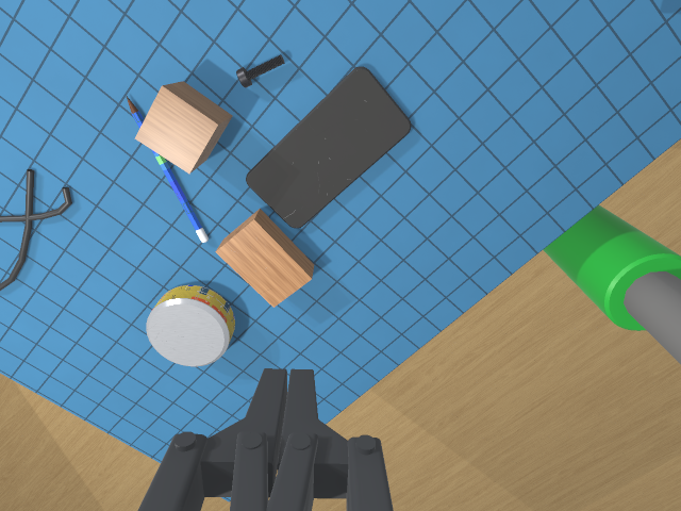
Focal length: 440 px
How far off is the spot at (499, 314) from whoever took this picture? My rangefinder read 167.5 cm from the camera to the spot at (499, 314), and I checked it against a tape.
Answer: 167.5 cm.
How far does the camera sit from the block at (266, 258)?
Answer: 49.7 cm from the camera.
